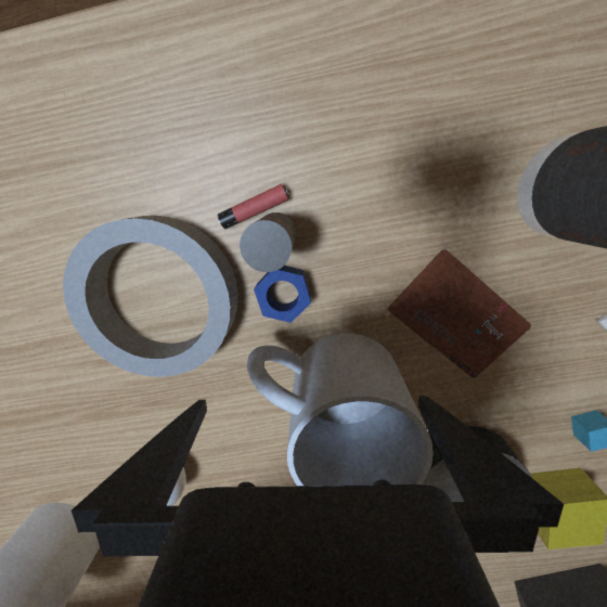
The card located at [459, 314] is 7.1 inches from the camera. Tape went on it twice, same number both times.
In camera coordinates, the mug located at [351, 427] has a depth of 7.8 inches.
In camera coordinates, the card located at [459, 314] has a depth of 7.1 inches.
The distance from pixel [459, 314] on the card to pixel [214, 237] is 5.2 inches.
